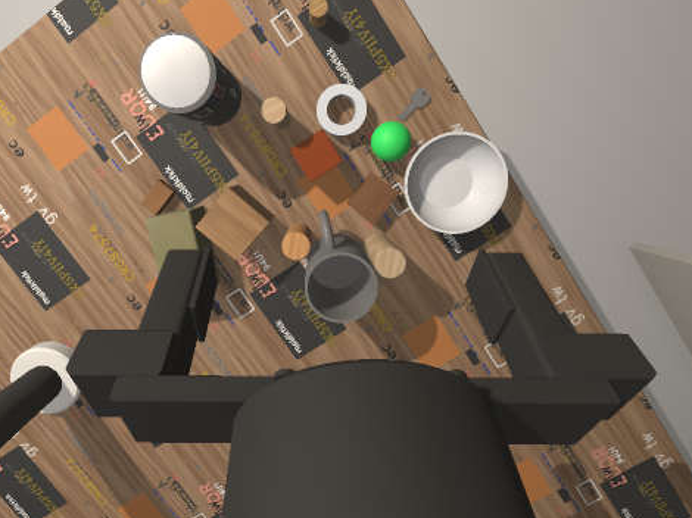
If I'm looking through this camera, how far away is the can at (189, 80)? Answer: roughly 30.8 centimeters
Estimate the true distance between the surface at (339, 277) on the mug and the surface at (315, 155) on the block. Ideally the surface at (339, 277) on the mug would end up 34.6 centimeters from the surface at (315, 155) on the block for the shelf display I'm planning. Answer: roughly 15 centimeters
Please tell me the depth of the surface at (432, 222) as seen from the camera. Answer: roughly 45.3 centimeters
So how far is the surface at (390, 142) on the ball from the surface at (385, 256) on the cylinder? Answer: roughly 12 centimeters
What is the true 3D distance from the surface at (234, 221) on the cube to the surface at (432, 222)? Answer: roughly 21.6 centimeters
